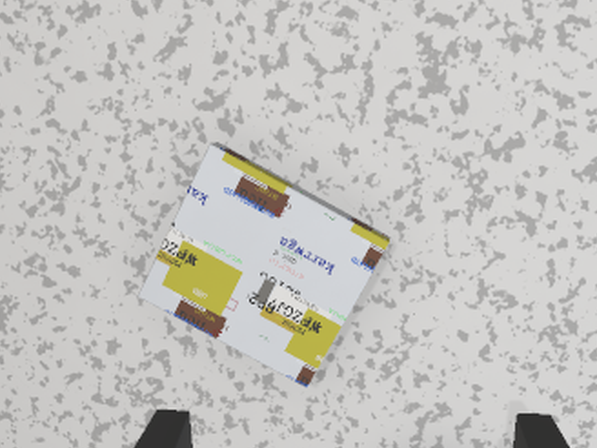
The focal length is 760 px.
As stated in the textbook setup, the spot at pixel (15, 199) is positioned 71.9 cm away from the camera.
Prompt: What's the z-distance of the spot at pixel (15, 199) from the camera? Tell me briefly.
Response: 71.9 cm, going by the figure you gave.

